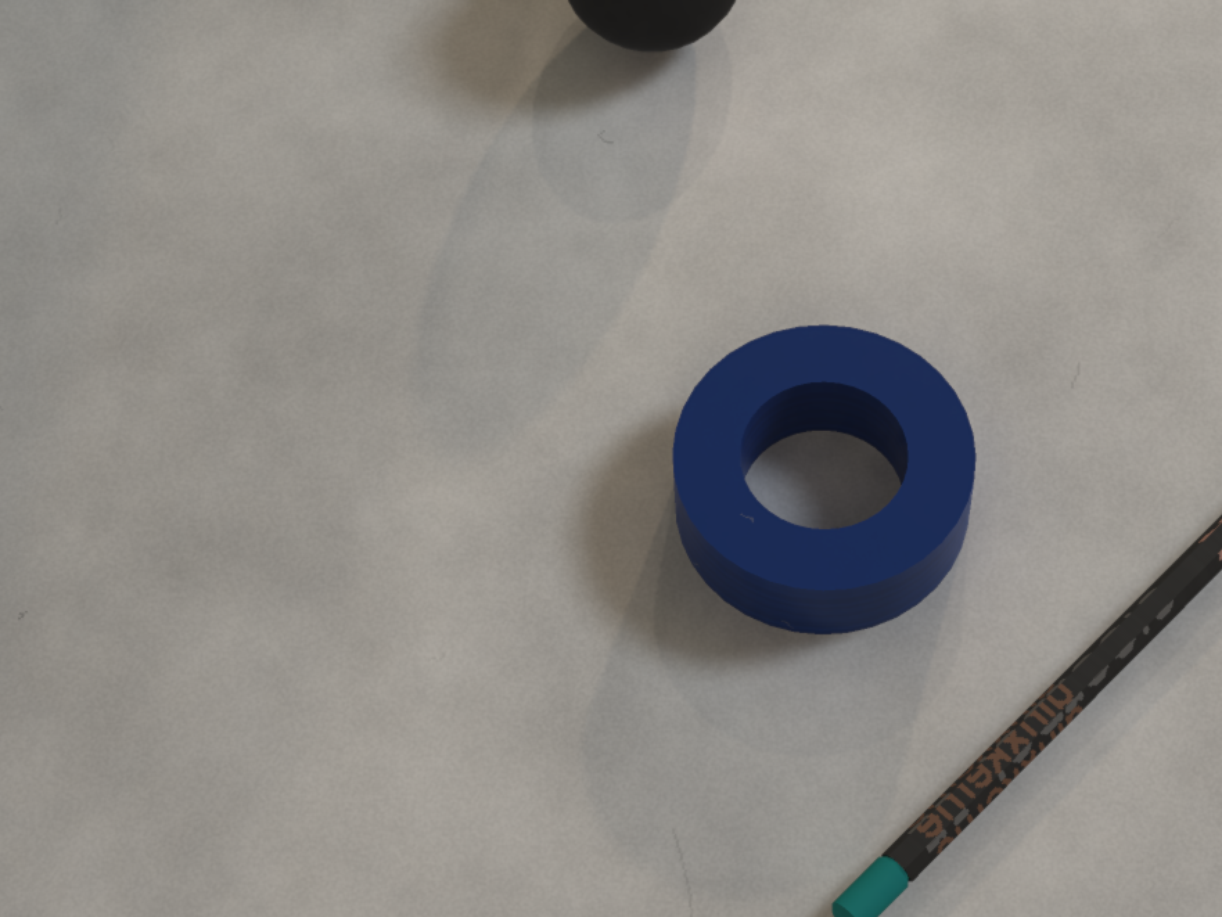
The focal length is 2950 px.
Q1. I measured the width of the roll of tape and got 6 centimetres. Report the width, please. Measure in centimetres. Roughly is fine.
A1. 6 centimetres wide.

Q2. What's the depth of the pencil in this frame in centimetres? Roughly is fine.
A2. Depth: 58 centimetres.

